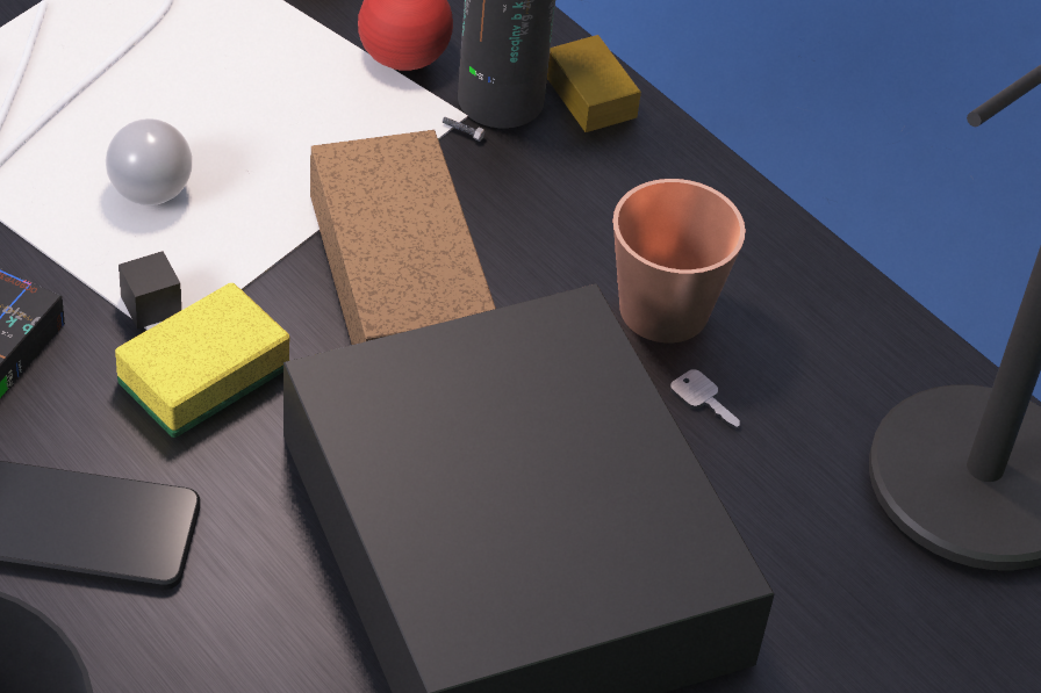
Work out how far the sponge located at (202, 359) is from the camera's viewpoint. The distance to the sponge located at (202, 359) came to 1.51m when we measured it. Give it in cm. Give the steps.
Depth = 151.0 cm, as given
There's nothing to calculate: the depth is 151.0 cm.
